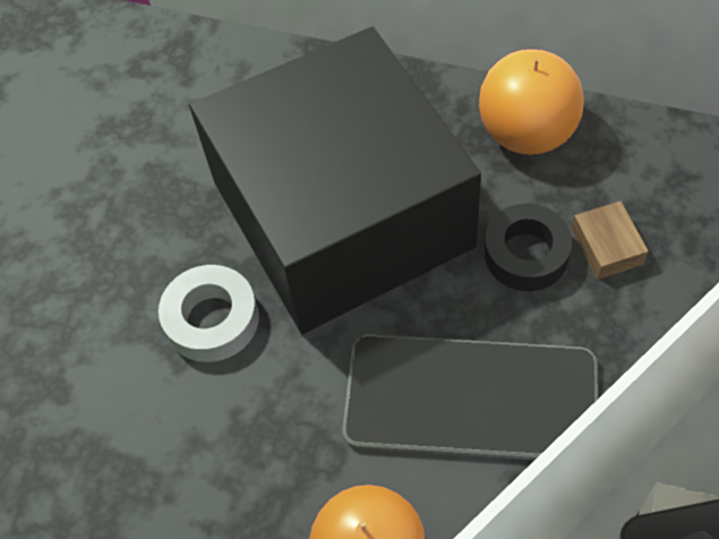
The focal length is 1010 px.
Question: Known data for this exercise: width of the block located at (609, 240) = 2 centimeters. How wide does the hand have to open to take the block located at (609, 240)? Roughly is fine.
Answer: The block located at (609, 240) measures 2 centimeters across.

